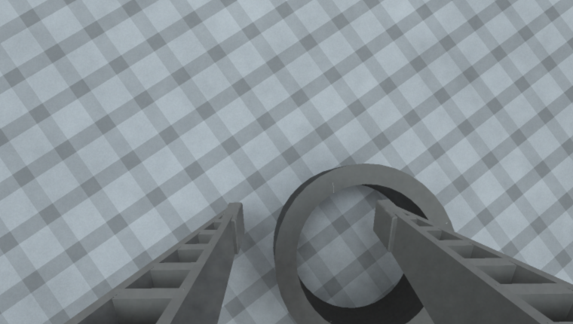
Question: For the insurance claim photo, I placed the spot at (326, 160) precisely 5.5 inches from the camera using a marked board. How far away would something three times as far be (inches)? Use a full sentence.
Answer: That would be 16.5 inches.

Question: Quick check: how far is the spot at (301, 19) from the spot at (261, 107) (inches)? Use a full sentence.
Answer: The vector from the spot at (301, 19) to the spot at (261, 107) has a length of 2.6 inches.

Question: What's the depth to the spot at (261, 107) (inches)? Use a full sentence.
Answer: The camera is separated from the spot at (261, 107) by 5.5 inches.

